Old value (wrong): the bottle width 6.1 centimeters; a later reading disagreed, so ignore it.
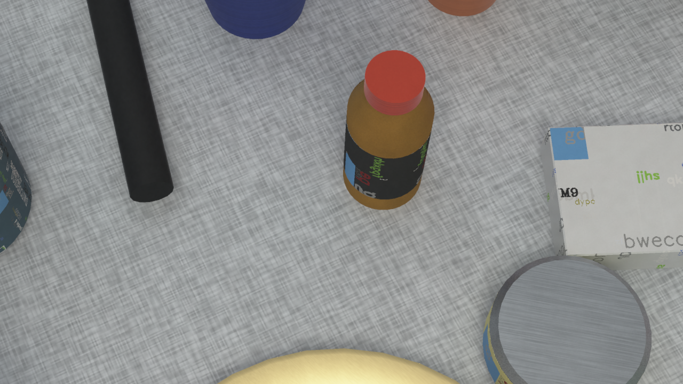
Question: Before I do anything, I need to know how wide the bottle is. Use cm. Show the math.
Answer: Depth ≈ 61.5 cm
Edge pixels: (346, 122), (429, 137)
Apparent span = sqrt((429 - 346)^2 + (137 - 122)^2) = 84 px
Focal length ≈ 1190 px
Physical span = depth * apparent span / focal length = 61.5 * 84 / 1190 = 4.3 cm
